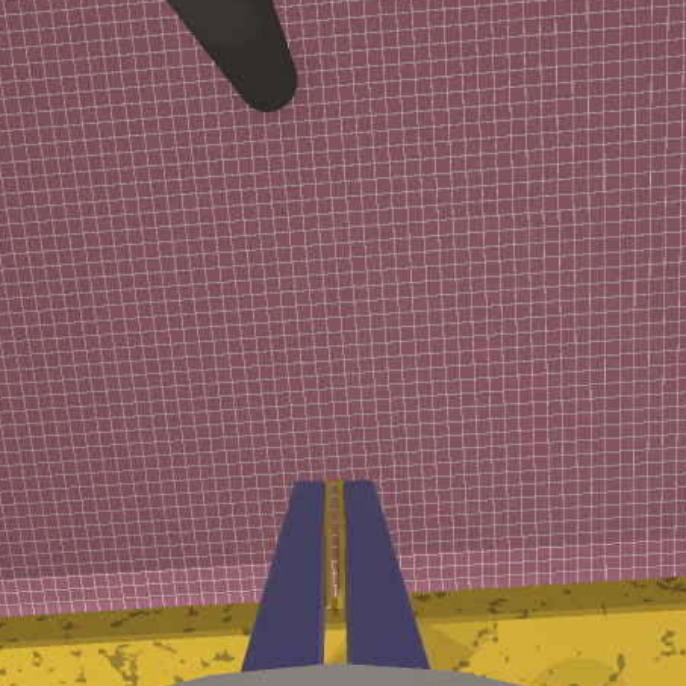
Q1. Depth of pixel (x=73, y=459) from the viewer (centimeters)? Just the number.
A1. 106.3

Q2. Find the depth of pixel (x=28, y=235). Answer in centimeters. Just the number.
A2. 101.1

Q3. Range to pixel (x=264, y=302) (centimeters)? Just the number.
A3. 101.9

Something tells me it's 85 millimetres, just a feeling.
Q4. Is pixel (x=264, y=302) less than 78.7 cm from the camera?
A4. No

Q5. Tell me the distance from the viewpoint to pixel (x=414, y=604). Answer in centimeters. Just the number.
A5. 31.5

